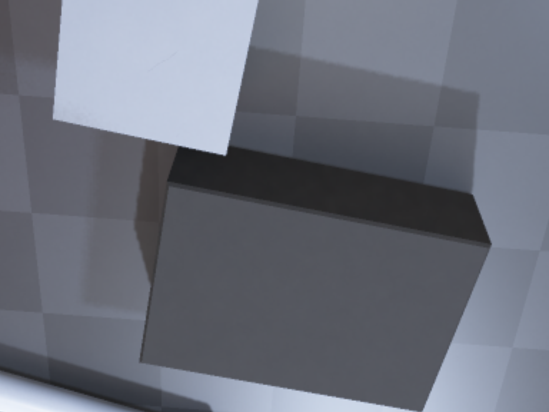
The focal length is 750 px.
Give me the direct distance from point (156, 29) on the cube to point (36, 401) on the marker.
0.148 m
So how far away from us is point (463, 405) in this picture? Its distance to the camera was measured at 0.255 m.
0.255 m
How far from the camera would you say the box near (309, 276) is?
0.197 m
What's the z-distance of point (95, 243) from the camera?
0.226 m
